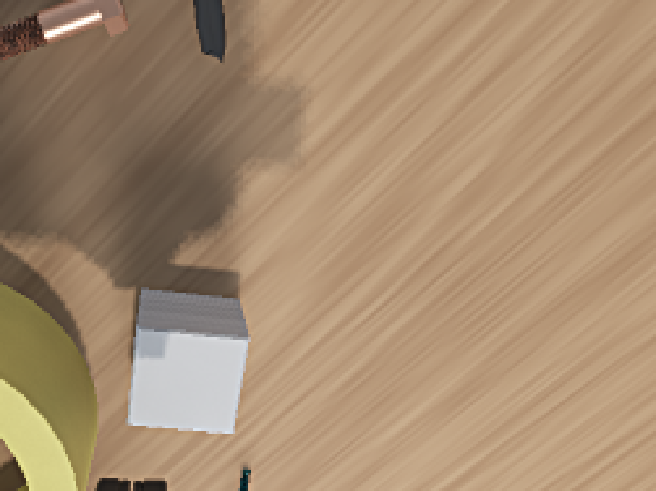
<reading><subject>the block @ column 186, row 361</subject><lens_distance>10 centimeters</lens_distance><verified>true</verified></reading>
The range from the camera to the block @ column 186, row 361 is 10 centimeters.
